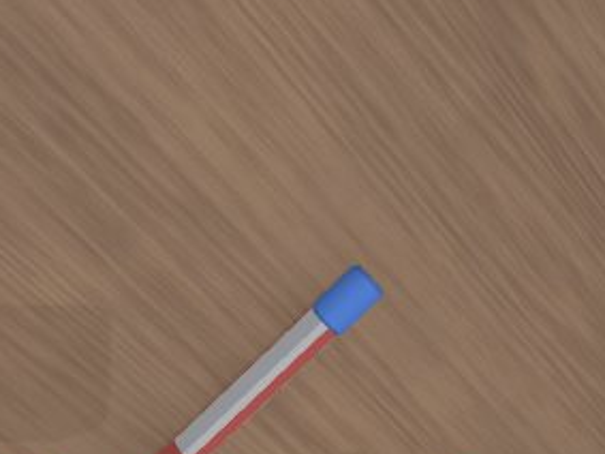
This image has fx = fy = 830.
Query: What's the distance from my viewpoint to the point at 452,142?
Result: I'd say 18.9 cm.
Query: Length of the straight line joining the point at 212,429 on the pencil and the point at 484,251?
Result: I'd say 7.6 cm.
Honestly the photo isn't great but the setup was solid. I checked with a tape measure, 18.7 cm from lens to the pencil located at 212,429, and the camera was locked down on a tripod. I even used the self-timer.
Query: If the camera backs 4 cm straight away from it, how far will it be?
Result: It works out to 22.7 cm.
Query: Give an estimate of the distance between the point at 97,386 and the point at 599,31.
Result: It comes to 13.9 cm.
